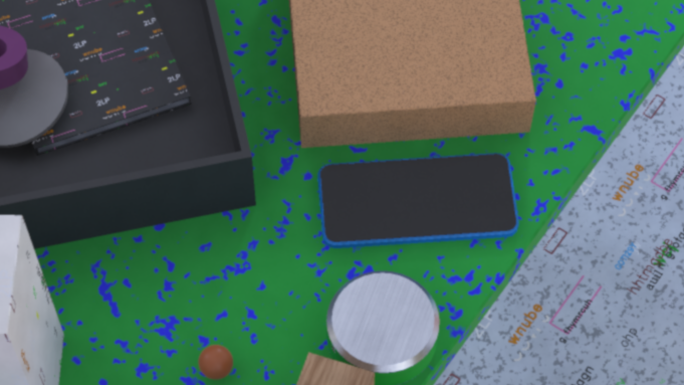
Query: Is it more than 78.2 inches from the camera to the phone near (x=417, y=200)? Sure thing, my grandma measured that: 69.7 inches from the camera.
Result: Nope
